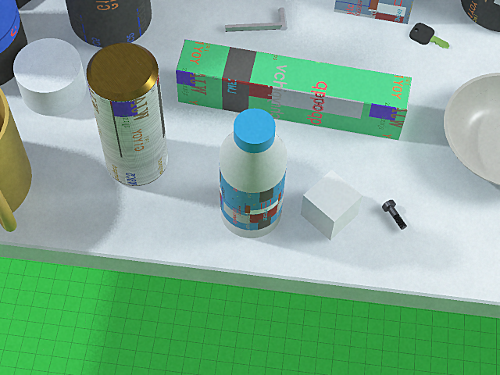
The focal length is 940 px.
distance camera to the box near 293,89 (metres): 0.786
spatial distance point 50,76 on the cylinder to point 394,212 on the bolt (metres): 0.313
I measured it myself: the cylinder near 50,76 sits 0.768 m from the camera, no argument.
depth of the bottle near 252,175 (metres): 0.658
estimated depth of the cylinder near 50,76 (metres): 0.768
